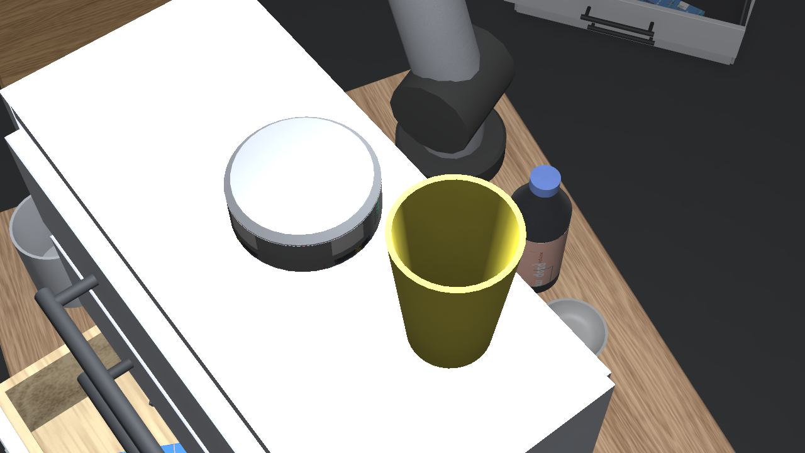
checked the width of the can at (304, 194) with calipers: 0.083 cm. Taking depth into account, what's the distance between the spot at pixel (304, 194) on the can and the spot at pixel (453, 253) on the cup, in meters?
0.088 m
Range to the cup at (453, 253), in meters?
0.611 m
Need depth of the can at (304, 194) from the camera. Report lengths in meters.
0.635 m
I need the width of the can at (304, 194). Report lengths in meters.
0.083 cm can't be right. It looks like about 0.083 m.
